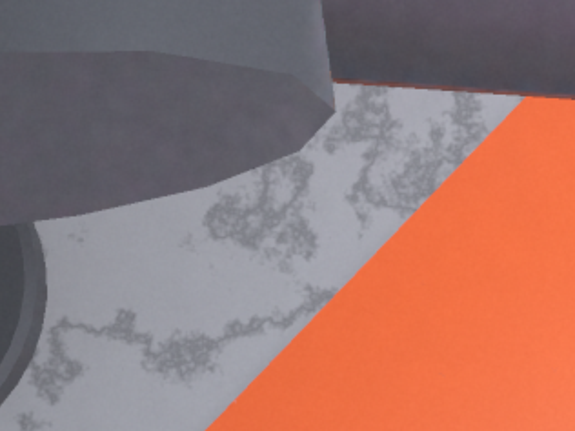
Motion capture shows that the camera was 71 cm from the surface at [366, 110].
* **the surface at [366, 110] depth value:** 71 cm
